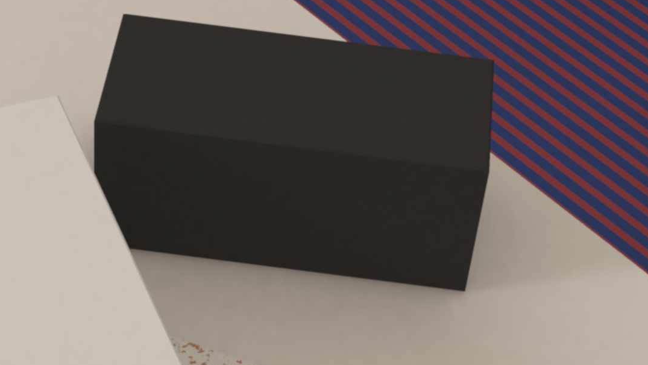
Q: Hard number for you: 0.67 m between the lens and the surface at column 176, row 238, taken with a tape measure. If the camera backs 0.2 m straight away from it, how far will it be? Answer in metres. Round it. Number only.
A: 0.87
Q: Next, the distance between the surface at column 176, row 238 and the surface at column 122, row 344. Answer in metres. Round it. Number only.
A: 0.13
